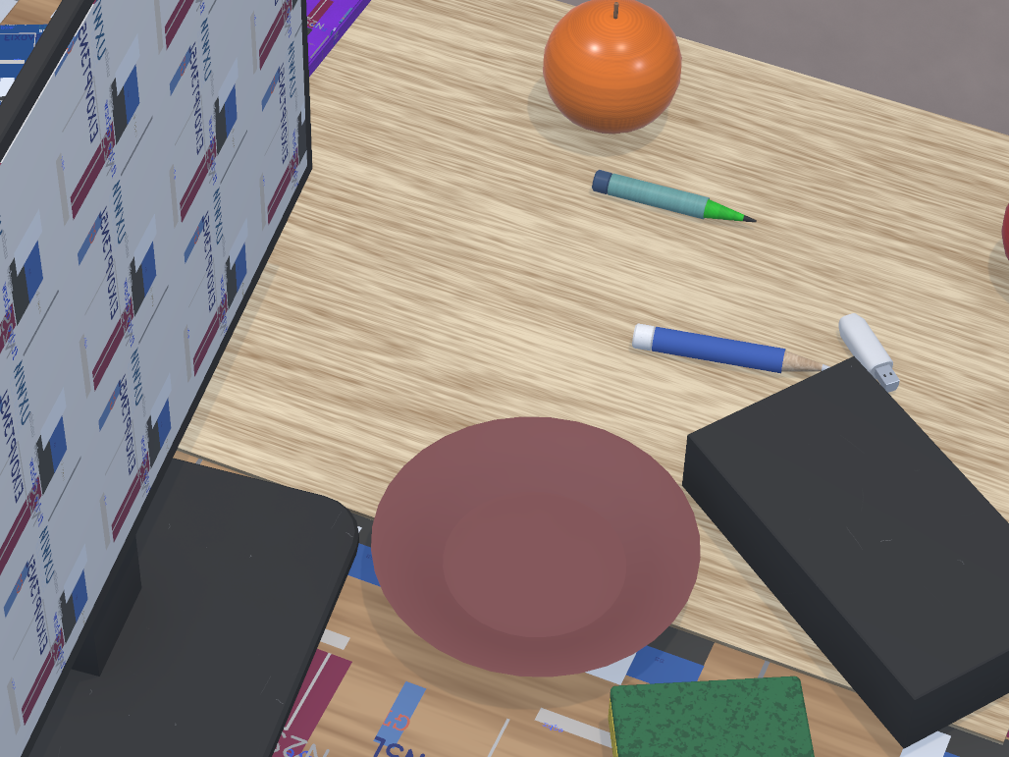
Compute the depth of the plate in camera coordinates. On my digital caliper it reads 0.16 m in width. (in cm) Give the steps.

Physical span ≈ 16.0 cm (from the question)
Endpoints: (371, 540), (700, 553)
Span in the image = sqrt((700 - 371)^2 + (553 - 540)^2) = 329 px
Focal length ≈ 2940 px
Distance = focal length * physical span / span in the image = 2940 * 16.0 / 329 = 143.0 cm
